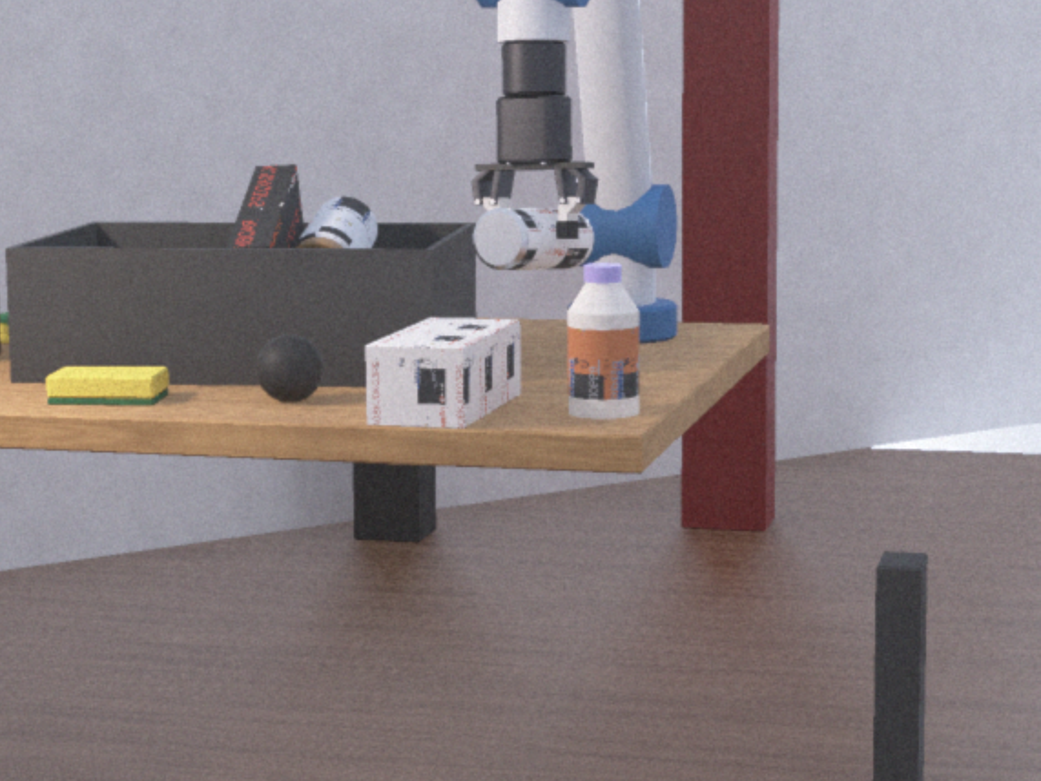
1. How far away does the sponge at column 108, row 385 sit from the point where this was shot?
about 2.05m
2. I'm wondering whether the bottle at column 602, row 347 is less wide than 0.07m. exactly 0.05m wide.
yes
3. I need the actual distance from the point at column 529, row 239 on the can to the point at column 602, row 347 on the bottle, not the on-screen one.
about 0.16m
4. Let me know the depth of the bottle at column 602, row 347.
about 1.82m
